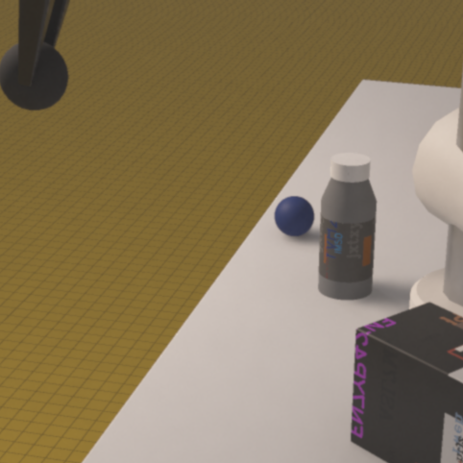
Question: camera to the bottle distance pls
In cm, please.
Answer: 107.3 centimetres.

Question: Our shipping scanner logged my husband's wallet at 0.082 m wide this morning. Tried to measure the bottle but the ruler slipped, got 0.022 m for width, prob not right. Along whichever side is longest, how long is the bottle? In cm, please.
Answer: 11.3 centimetres.

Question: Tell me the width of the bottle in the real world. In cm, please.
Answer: 4.2 centimetres.

